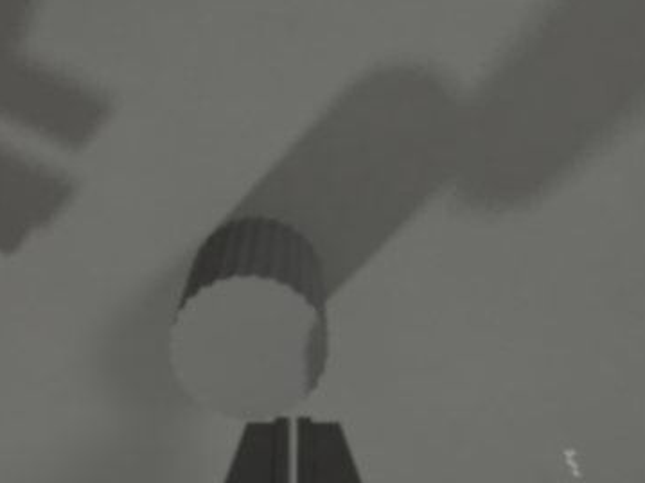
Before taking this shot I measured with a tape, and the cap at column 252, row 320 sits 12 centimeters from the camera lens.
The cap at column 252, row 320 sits 12 centimeters from the camera.
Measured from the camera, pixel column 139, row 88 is 13.6 centimeters away.
